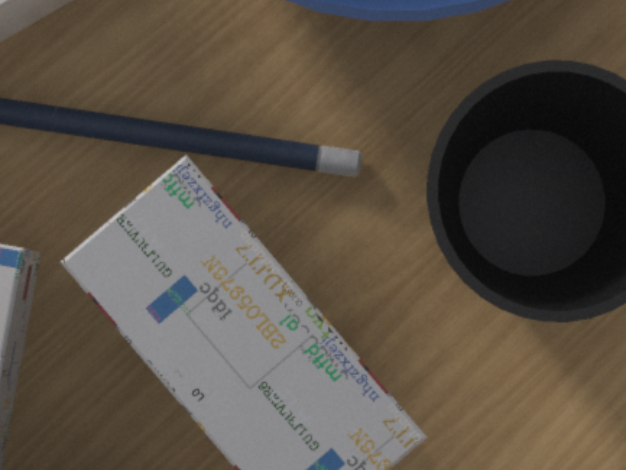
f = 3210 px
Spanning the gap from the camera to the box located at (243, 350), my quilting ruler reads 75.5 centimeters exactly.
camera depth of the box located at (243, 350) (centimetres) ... 75.5
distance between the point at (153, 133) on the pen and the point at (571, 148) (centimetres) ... 12
